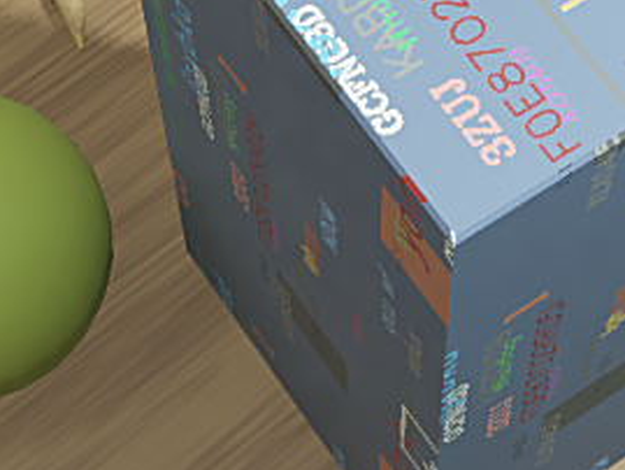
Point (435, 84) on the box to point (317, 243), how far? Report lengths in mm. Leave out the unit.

65

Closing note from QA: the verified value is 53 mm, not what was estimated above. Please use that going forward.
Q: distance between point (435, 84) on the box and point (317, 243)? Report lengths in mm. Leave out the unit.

53

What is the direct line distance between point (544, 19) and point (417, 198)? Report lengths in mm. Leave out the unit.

26

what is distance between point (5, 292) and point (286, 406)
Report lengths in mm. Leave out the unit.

57

